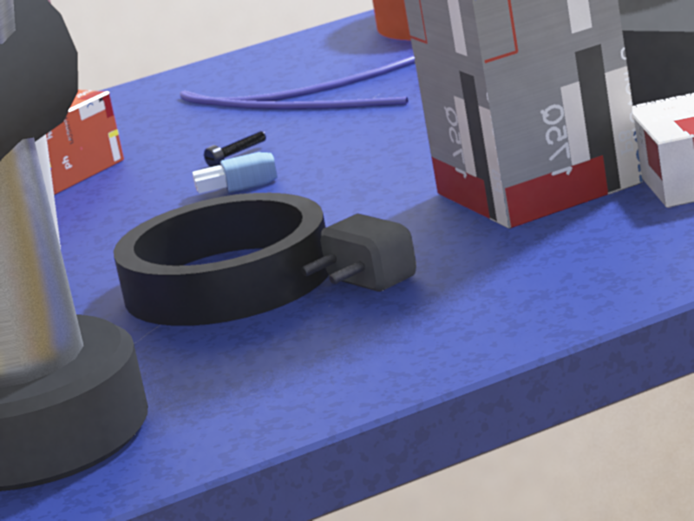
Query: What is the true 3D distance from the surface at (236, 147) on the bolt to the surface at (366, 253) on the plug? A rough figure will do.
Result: It's about 23 cm.
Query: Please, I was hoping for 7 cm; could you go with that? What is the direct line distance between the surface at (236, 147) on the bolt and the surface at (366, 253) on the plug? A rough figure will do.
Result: About 23 cm.
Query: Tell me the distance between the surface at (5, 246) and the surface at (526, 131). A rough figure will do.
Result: My estimate is 27 cm.
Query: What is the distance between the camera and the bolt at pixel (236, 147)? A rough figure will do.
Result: About 113 cm from the camera.
